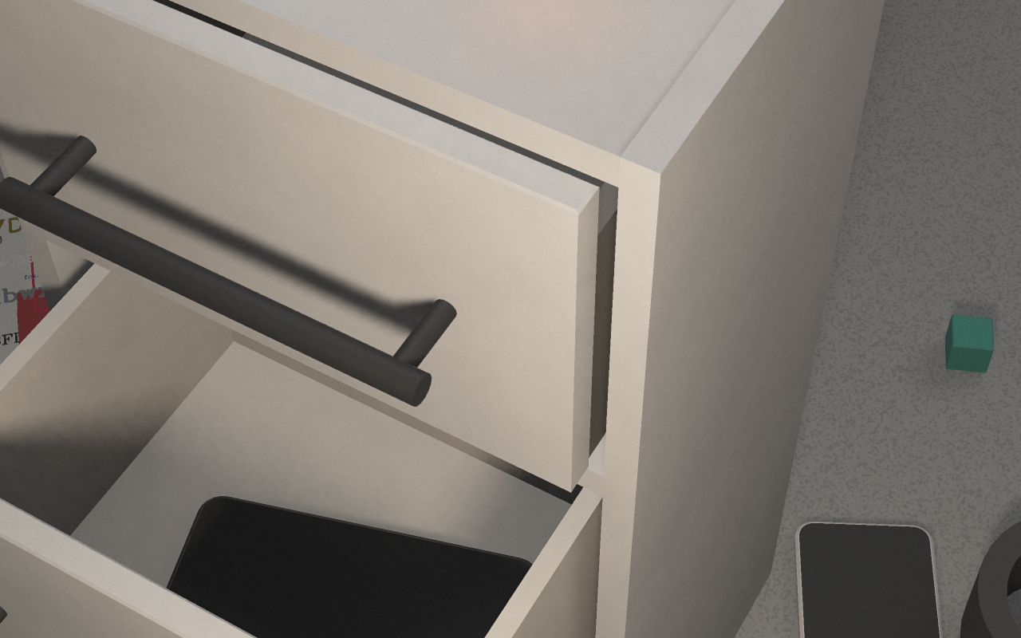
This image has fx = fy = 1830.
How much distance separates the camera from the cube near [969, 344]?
40.2 in
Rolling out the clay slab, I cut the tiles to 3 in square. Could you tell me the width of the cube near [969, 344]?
1 in
